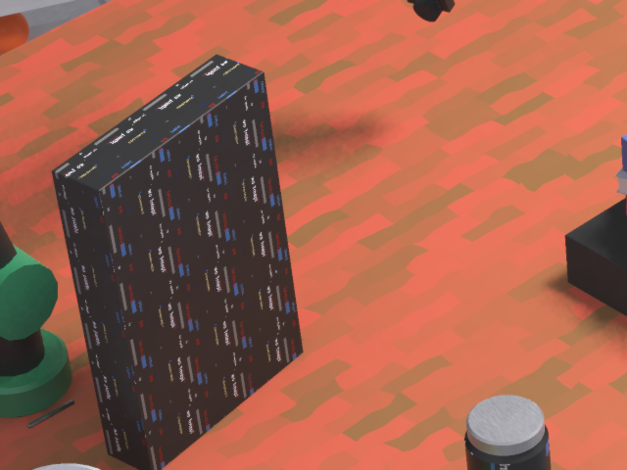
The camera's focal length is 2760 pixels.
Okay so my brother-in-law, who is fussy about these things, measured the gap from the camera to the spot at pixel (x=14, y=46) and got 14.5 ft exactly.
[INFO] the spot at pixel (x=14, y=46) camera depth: 14.5 ft
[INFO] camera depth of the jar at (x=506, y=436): 7.4 ft
